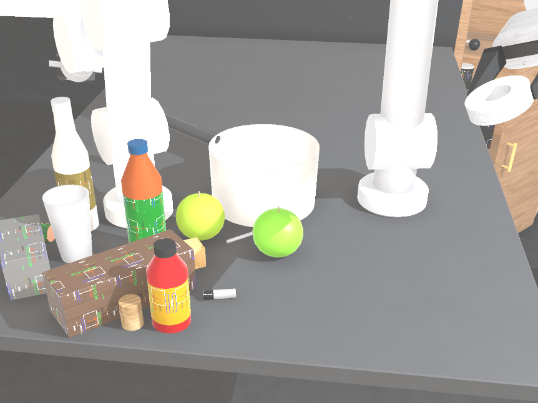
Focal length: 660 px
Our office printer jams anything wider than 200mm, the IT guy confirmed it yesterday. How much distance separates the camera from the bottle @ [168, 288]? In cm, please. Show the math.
Physical span: about 5.4 cm
Edge pixels: (148, 287), (188, 284)
Apparent span = sqrt((188 - 148)^2 + (287 - 284)^2) = 40 px
Distance from the camera = focal length * physical span / apparent span = 660 * 5.4 / 40 = 89.1 cm
